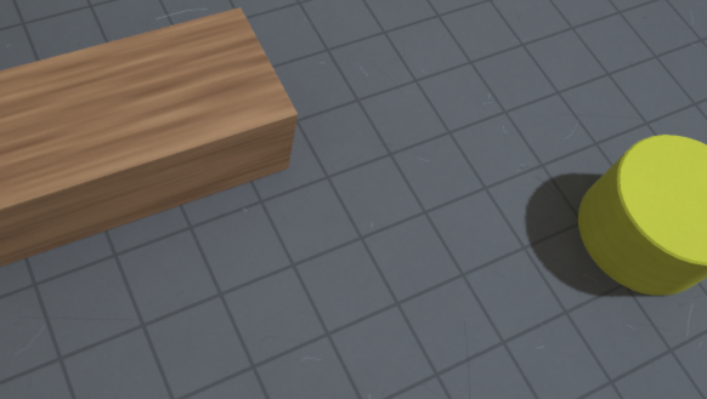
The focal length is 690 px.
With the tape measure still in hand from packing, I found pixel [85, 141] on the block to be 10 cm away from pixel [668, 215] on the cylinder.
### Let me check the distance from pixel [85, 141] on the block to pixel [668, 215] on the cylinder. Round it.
10 cm, as you mentioned.

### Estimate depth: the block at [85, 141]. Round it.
11 cm.

